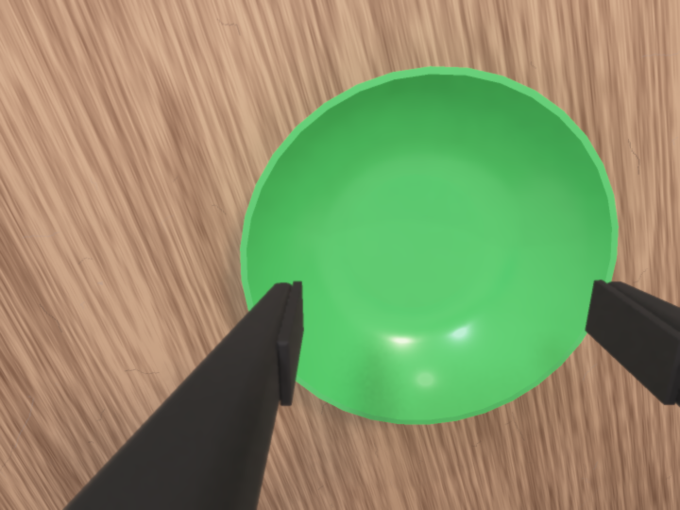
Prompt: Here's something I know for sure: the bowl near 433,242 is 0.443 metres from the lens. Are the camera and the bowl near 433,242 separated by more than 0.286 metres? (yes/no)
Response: yes

